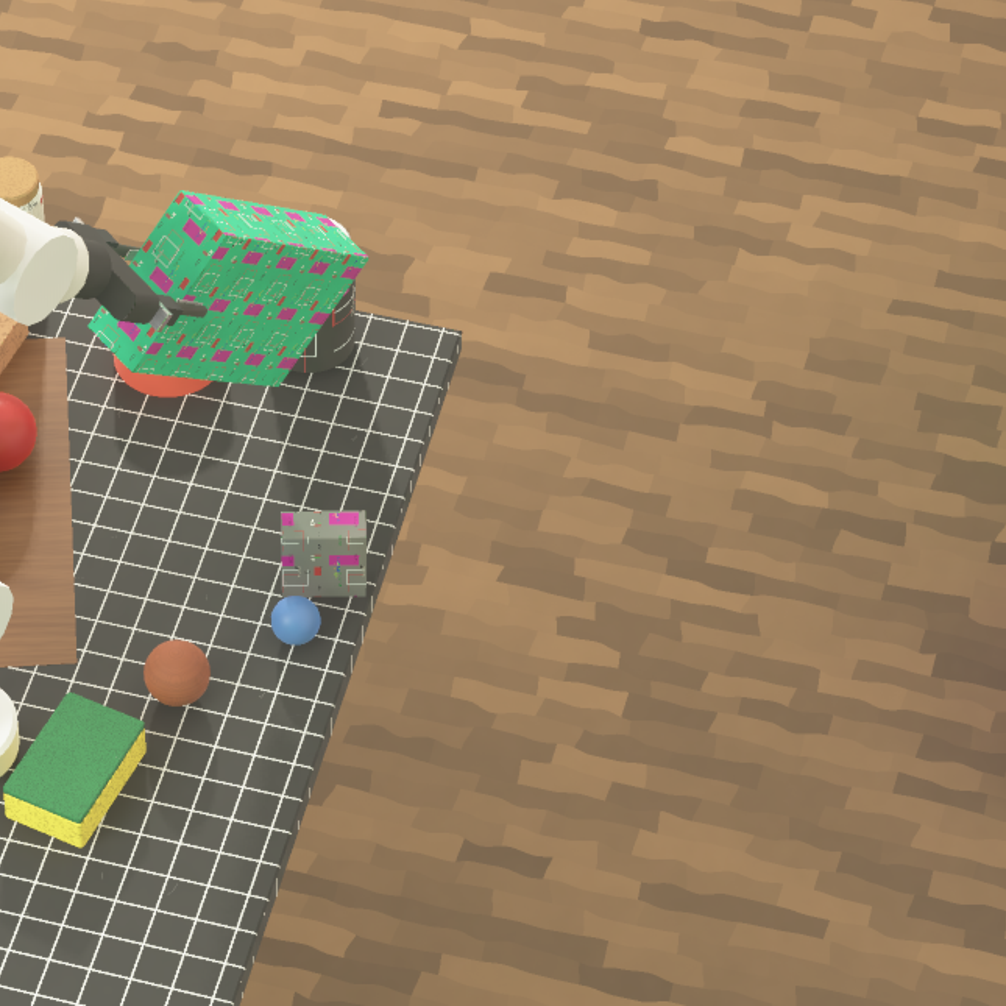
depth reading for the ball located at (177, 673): 10.4 ft
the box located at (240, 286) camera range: 10.3 ft
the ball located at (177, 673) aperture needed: 0.2 ft
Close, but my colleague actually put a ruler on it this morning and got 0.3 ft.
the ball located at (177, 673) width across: 0.3 ft
